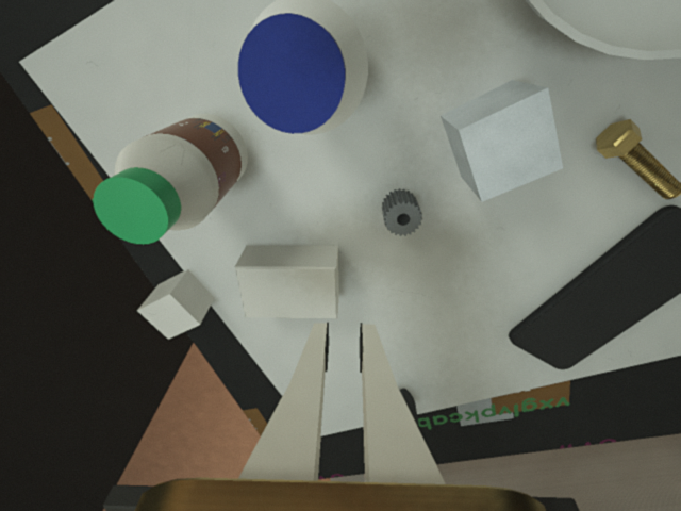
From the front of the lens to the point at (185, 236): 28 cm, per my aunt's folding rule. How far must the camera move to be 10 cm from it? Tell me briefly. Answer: That would be 18 cm.
